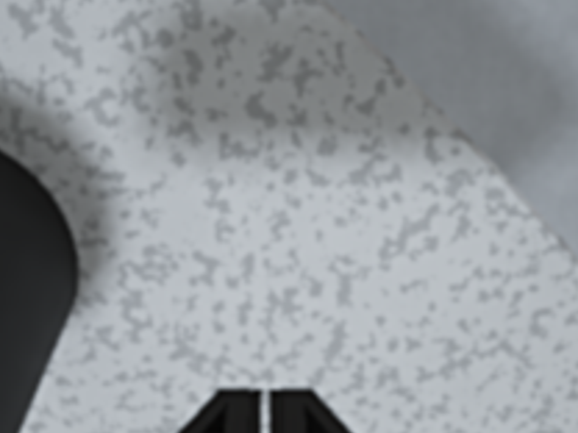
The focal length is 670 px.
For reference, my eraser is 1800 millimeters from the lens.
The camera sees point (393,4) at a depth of 871 millimeters.
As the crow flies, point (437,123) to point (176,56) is 79 millimeters.
